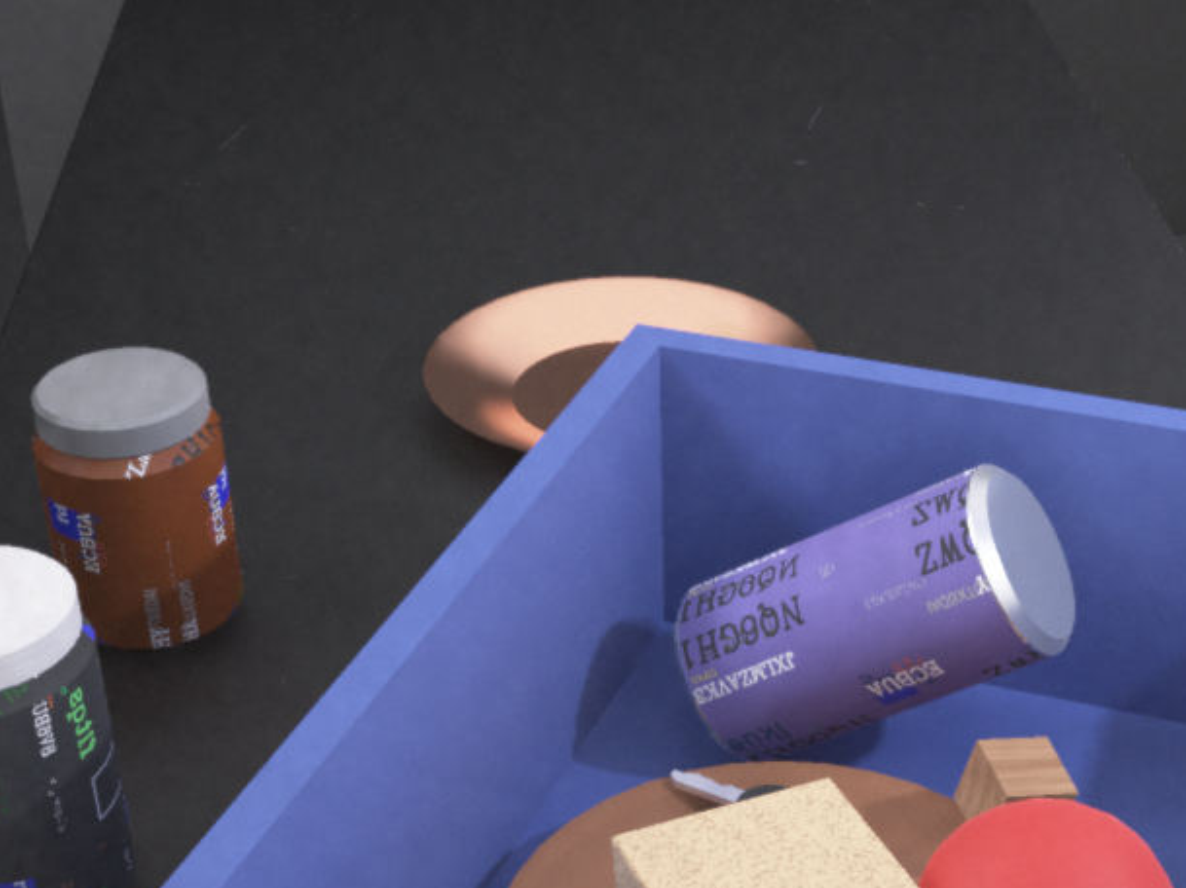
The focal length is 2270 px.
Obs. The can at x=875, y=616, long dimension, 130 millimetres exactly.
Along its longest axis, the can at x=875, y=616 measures 130 millimetres.
